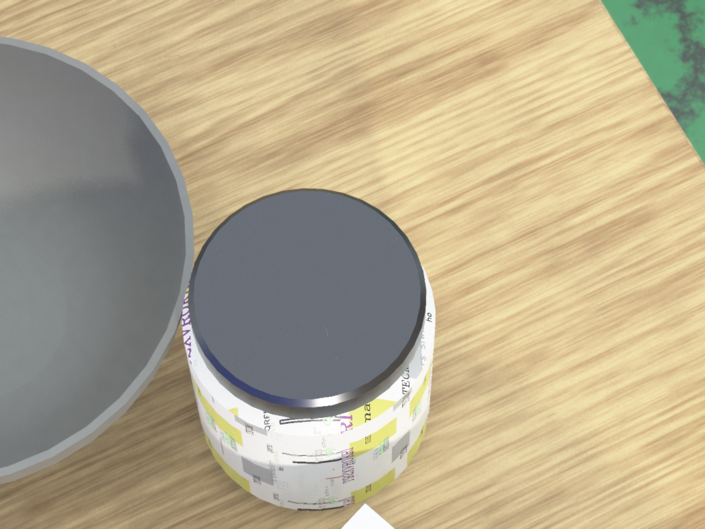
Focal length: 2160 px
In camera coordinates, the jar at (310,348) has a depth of 71 centimeters.
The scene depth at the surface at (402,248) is 72 centimeters.
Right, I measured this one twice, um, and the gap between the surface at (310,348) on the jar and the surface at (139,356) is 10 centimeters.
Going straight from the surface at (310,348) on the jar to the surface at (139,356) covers 10 centimeters.
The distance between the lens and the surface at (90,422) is 72 centimeters.
